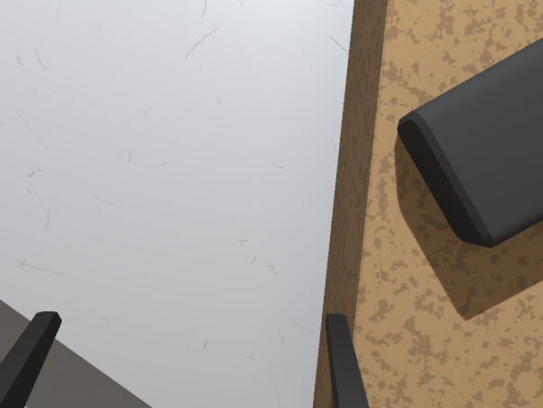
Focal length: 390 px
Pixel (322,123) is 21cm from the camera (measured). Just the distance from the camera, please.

21cm.

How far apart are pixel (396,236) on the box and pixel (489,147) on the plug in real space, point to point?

4cm.

